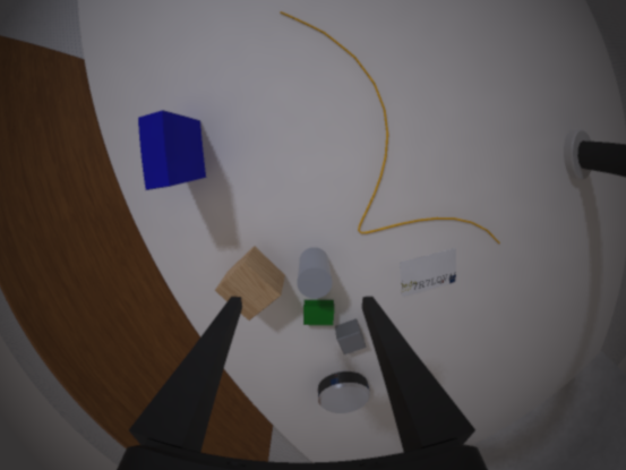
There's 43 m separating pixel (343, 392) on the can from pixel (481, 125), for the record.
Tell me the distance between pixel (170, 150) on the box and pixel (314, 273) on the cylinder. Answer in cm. 18.5 cm
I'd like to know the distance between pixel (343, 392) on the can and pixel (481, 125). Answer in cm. 43 m can't be right. It looks like about 43.1 cm.
